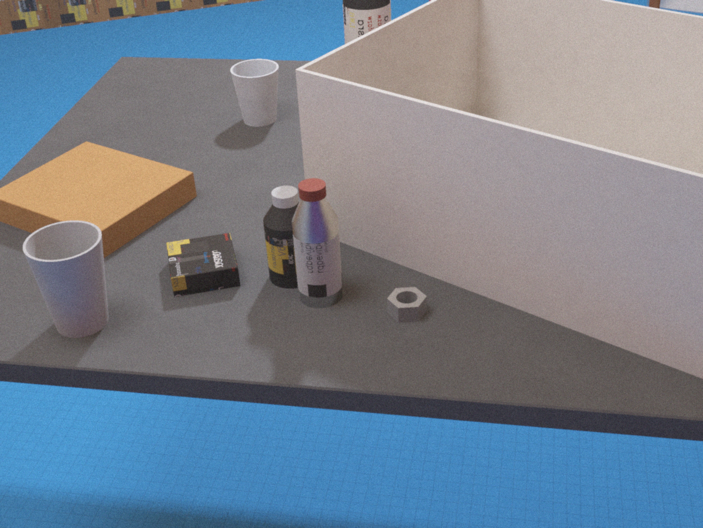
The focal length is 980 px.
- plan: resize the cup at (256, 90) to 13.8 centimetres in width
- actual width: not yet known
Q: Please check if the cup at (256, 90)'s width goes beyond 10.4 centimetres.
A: no
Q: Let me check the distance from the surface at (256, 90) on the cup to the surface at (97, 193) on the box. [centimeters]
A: 32.4 centimetres
